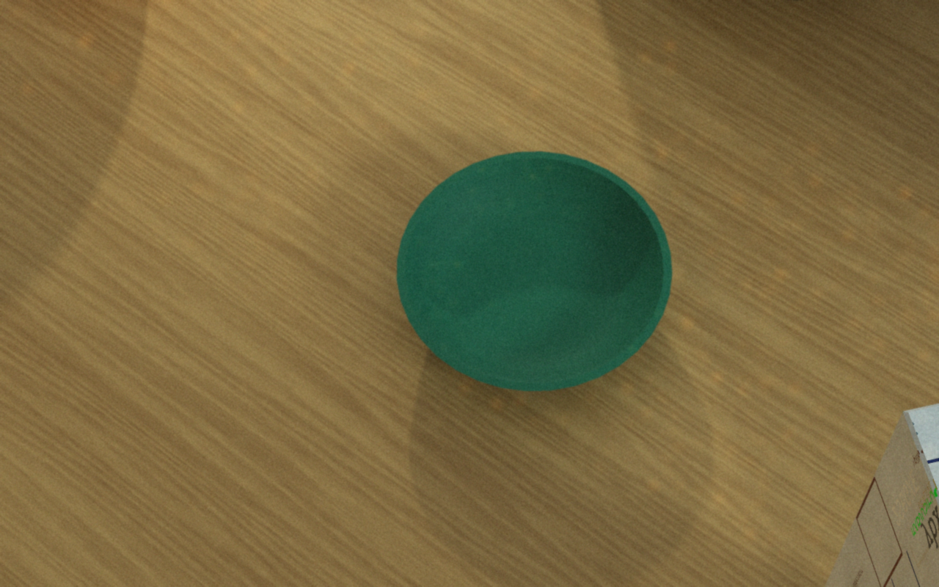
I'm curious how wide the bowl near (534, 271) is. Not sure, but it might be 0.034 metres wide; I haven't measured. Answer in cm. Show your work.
Depth ≈ 61.2 cm
Endpoints: (397, 271), (671, 271)
Apparent size = 671 − 397 = 274 px
Focal length ≈ 1760 px
True size = depth × apparent size / focal length = 61.2 × 274 / 1760 = 9.5 cm
